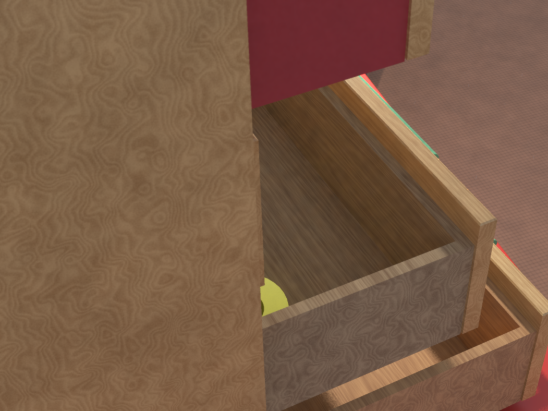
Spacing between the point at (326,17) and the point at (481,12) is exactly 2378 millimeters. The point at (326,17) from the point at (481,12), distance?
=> I get 2378 millimeters.
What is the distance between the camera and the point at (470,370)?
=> That's 660 millimeters.
